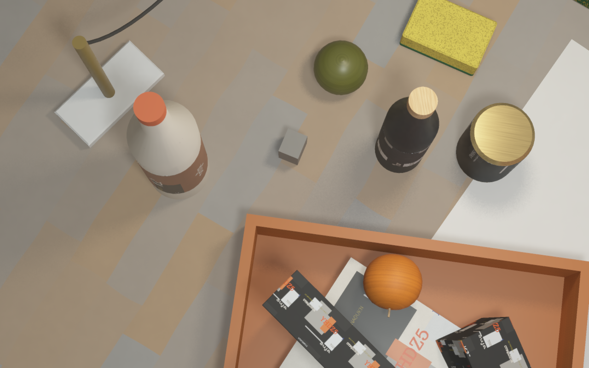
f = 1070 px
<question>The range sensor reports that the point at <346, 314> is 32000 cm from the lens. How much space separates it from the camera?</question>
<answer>32000 cm can't be right. It looks like about 124.3 cm.</answer>
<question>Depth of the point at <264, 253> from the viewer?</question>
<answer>129 cm</answer>
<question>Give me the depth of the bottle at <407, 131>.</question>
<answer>115.1 cm</answer>
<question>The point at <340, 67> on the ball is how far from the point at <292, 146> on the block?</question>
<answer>11 cm</answer>
